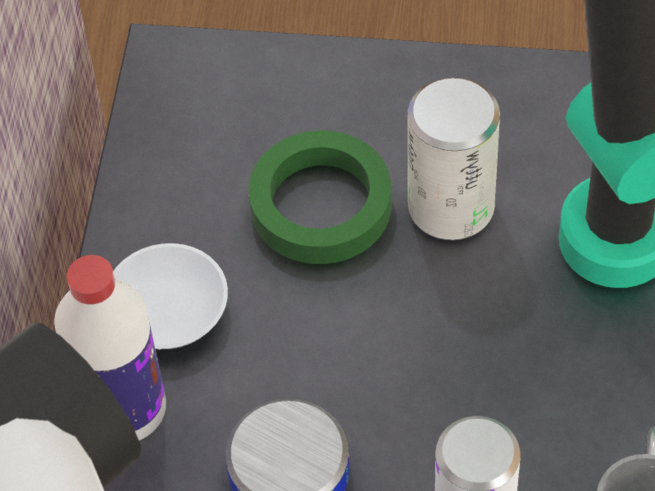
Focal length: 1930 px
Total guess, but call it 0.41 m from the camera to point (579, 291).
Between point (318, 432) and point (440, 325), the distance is 0.14 m.
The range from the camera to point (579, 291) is 1.43 m.
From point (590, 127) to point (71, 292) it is 0.37 m.
